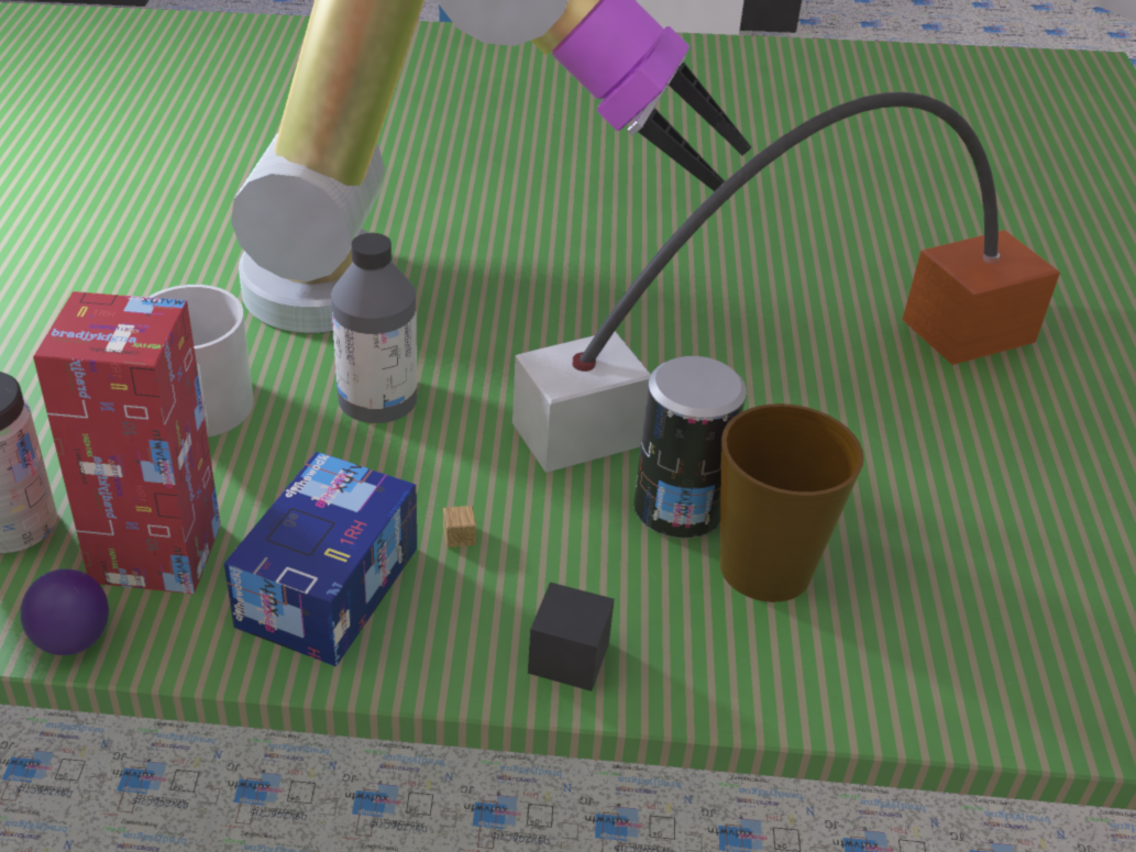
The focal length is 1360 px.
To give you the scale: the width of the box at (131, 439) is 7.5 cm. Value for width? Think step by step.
Physical span: about 7.5 cm (as stated)
Answer: 7.5 cm
